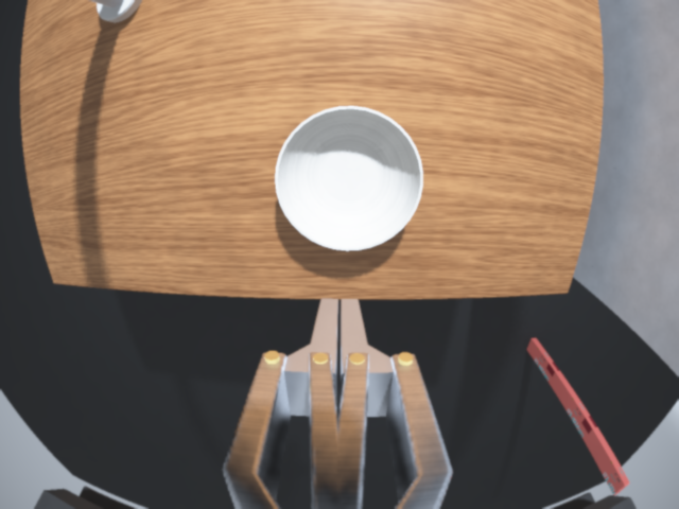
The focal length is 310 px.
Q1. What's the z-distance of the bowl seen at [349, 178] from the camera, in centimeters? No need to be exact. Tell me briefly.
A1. It's about 40 cm away.

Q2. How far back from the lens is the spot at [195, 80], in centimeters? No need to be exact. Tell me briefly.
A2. The camera is 35 cm from the spot at [195, 80].

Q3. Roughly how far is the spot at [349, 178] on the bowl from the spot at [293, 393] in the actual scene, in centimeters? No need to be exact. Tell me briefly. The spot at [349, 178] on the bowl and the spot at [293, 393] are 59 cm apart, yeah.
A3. The stated value is 59 cm.

